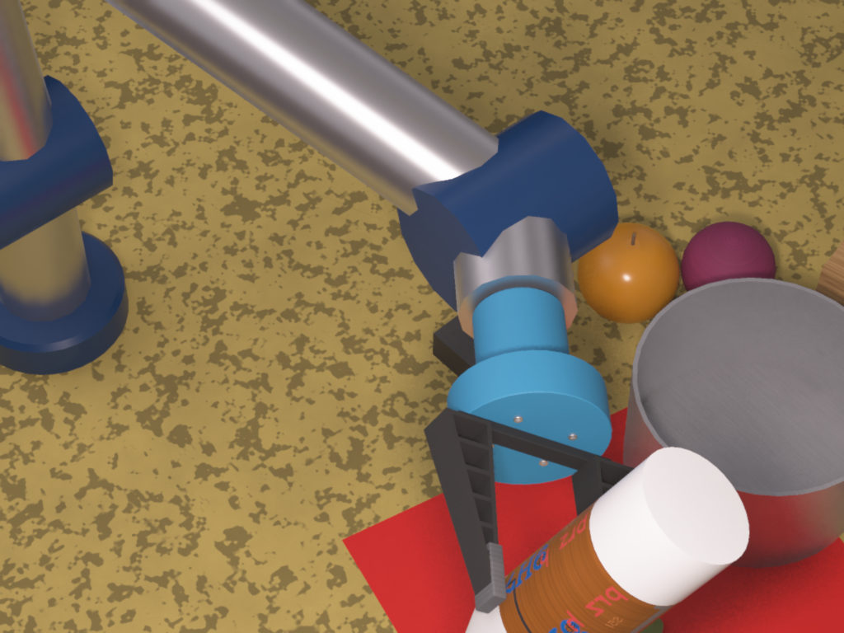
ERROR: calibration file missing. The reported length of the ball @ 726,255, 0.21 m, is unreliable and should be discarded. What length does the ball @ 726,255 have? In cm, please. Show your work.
Distance ≈ 144.1 cm
Endpoints: (682, 259), (770, 247)
Size in the image = √((770 - 682)² + (259 - 247)²) = 89 px
Focal length ≈ 2060 px
Real size = distance · size in the image / focal length = 144.1 · 89 / 2060 = 6.2 cm
